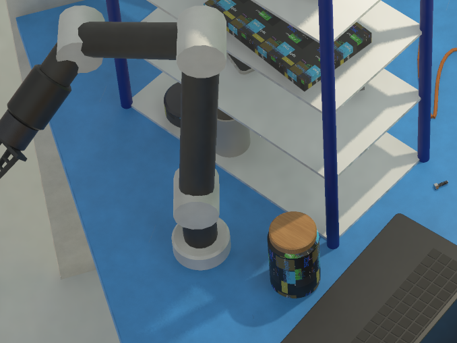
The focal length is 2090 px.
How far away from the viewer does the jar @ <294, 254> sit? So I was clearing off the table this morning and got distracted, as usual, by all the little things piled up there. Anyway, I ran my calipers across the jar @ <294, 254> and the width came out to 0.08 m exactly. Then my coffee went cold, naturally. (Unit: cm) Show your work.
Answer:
True span = 8.0 cm (as stated)
Opposite edges: (268, 255), (319, 253)
Span in the image = √((319 − 268)² + (255 − 253)²) = 51 px
Depth = focal length × true span ÷ span in the image = 2090 × 8.0 ÷ 51 = 327.8 cm
